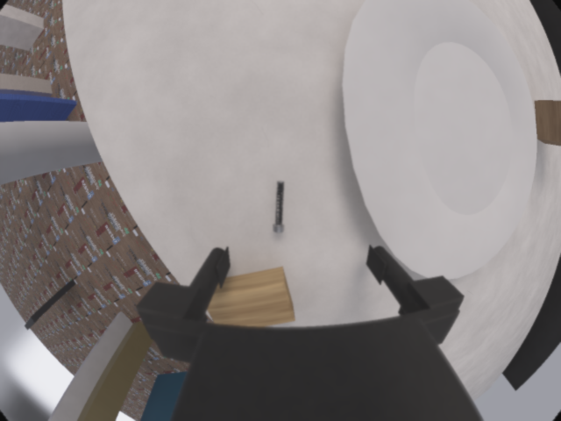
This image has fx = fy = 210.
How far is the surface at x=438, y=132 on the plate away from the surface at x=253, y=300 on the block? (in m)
0.145 meters.
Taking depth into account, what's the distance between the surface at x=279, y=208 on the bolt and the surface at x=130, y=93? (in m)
0.109 meters.
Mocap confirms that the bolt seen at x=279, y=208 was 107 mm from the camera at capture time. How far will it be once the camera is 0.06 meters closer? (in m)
0.047 meters.
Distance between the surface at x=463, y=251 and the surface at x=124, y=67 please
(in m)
0.256 meters.
